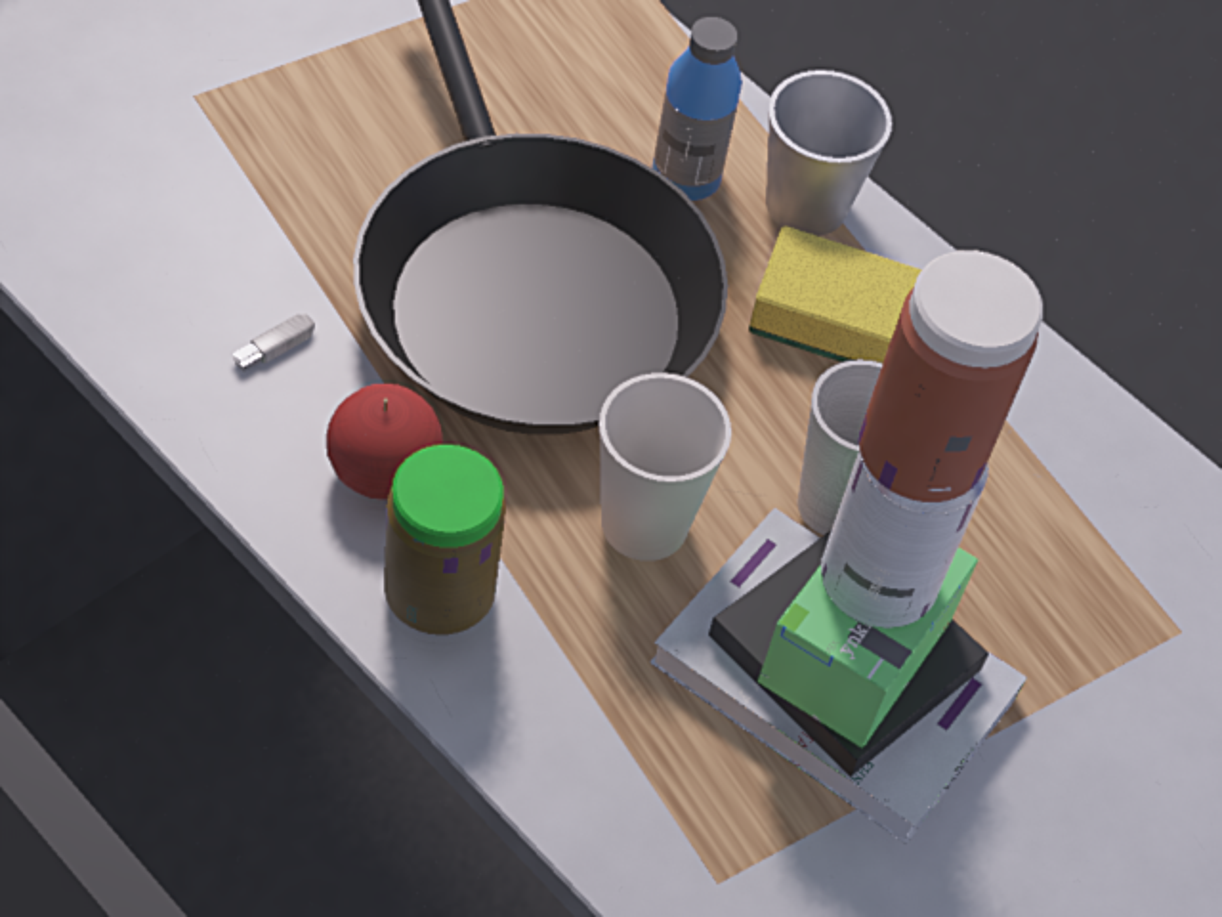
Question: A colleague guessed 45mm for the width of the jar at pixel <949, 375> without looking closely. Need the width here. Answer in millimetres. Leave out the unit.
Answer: 63

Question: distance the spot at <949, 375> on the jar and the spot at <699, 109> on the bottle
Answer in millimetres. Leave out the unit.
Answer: 480

